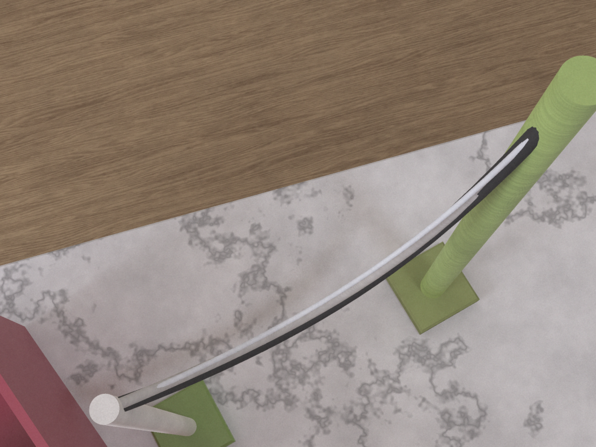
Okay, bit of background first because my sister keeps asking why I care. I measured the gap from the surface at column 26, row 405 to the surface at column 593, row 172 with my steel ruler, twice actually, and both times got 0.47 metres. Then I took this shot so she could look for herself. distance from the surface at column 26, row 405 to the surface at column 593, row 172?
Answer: 0.47 metres
